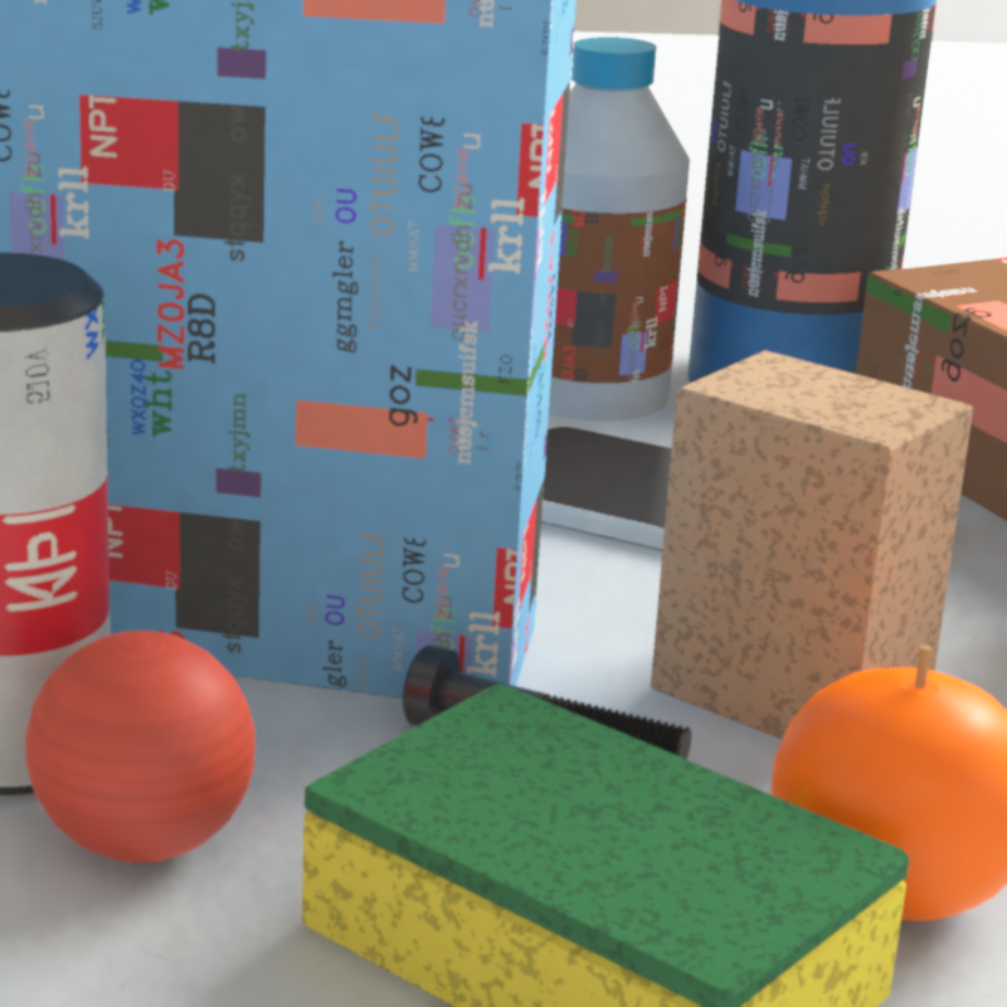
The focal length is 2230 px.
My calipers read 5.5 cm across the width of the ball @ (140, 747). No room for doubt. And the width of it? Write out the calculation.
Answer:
True size = 5.5 cm (given)
There's nothing to calculate: the width is 5.5 cm.
